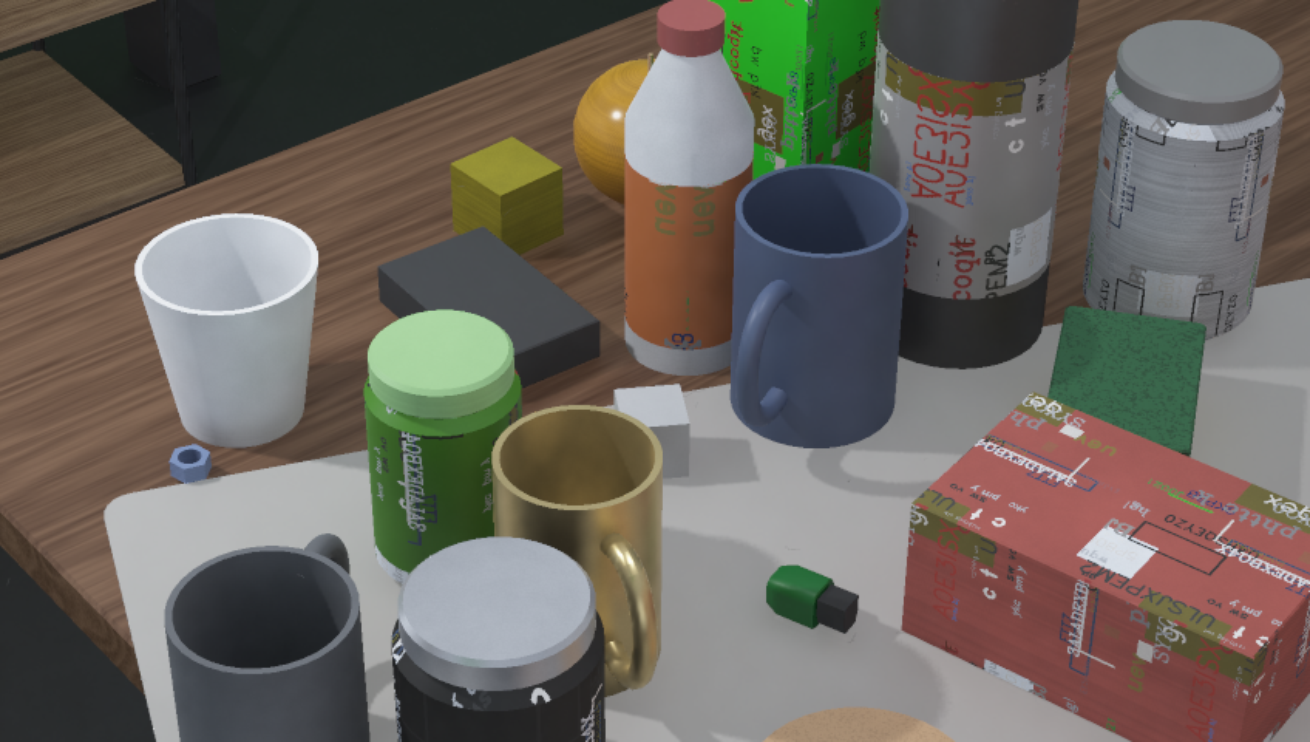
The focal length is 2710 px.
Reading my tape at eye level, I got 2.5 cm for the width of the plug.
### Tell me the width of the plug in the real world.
2.5 cm

